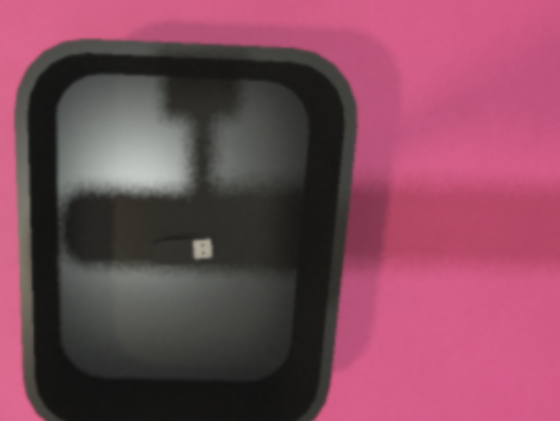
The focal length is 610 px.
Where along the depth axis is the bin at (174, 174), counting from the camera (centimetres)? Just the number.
39.3
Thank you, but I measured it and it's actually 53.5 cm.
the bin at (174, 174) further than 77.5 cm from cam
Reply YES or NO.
NO
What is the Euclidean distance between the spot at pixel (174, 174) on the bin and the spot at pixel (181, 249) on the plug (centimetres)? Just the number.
6.6
